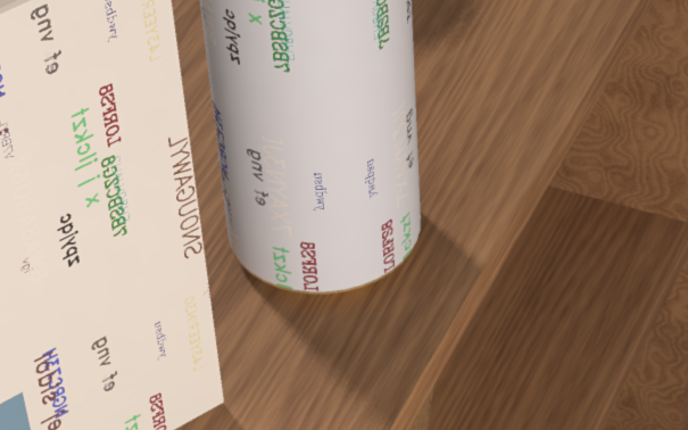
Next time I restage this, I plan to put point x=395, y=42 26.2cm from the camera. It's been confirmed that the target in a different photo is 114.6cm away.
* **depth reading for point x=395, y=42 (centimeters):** 56.2
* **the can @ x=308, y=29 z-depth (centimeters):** 54.4
